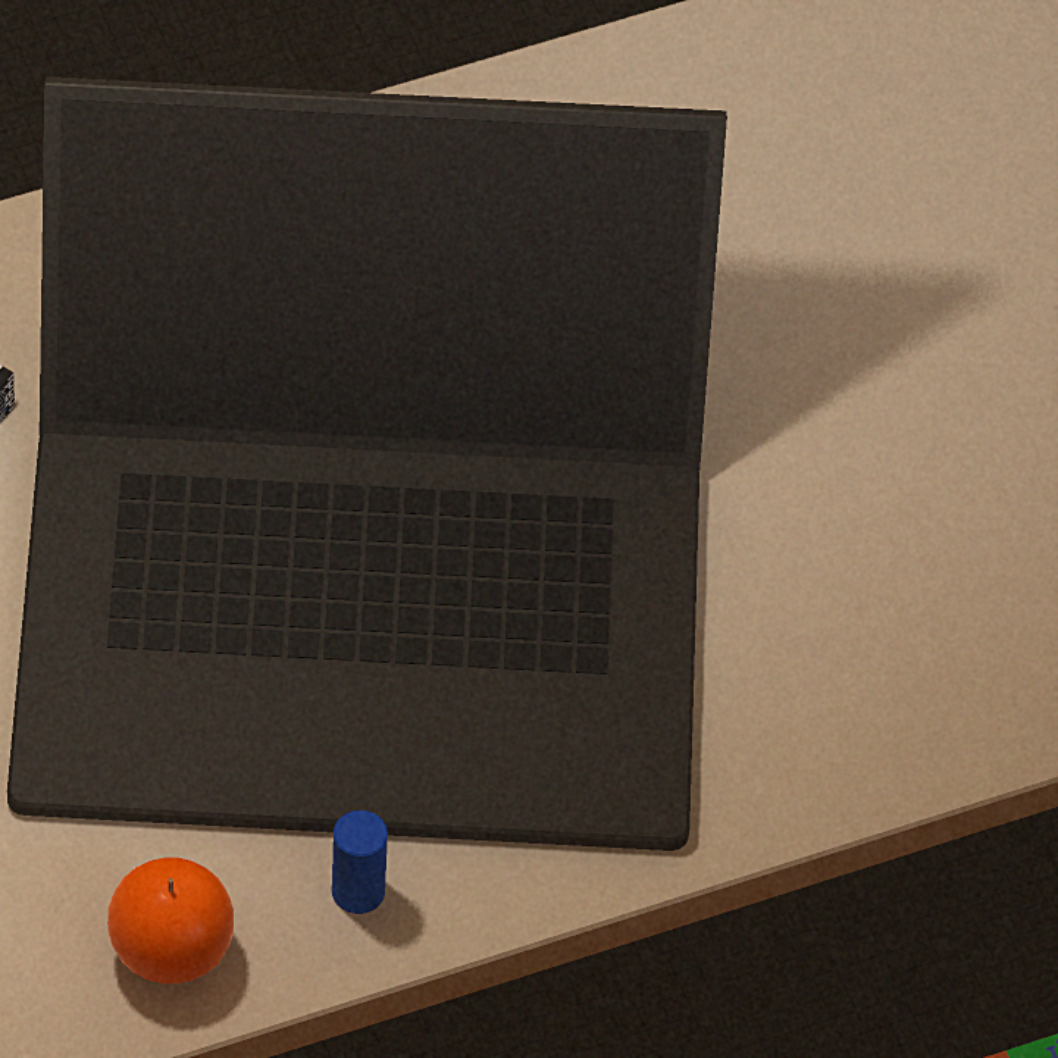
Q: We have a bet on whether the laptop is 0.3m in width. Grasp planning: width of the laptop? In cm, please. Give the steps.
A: Distance from the camera: about 383.4 cm
Edge pixels: (38, 446), (699, 480)
Size in the image = sqrt((699 - 38)^2 + (480 - 446)^2) = 662 px
Focal length: about 7160 px
Real size = distance from the camera * size in the image / focal length = 383.4 * 662 / 7160 = 35.4 cm
